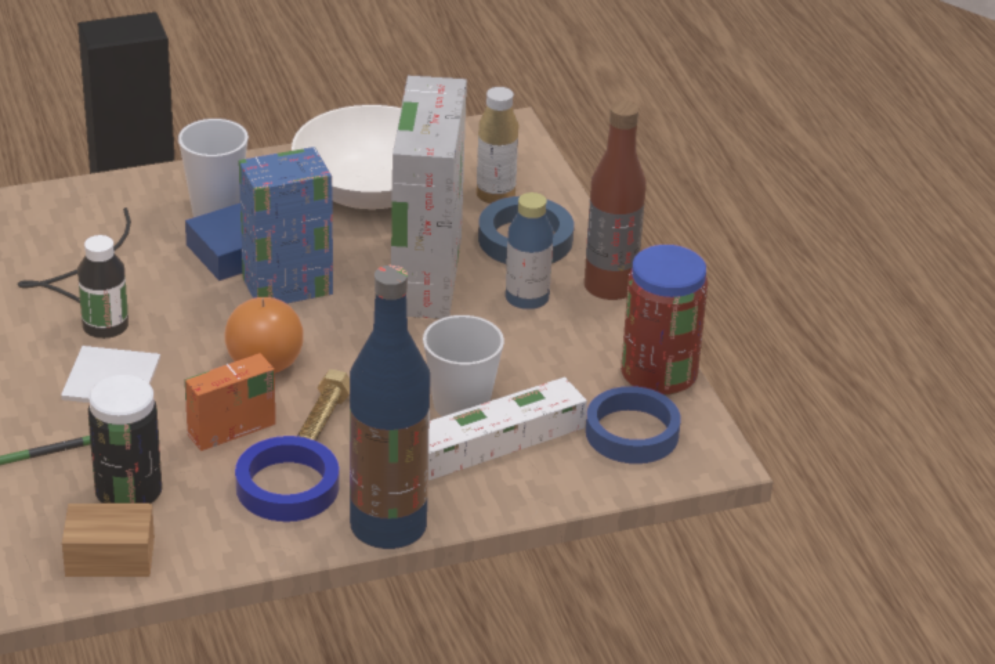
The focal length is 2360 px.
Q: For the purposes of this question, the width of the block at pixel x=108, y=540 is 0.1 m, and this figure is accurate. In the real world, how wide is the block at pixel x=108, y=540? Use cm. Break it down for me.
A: Real span ≈ 10.0 cm, as given
There's nothing to calculate: the width is 10.0 cm.
